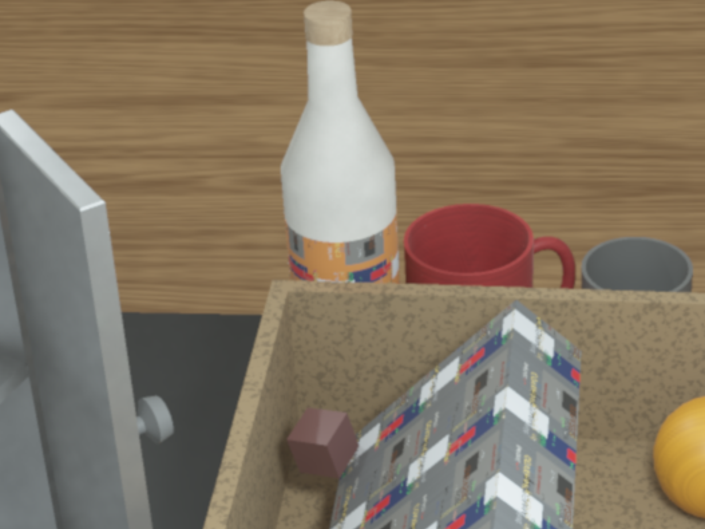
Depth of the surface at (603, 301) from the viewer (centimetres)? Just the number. 127.6
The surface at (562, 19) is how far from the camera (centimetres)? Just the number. 345.5
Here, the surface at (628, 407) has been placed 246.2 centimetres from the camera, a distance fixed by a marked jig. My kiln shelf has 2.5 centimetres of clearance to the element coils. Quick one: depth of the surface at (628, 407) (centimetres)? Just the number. 246.2
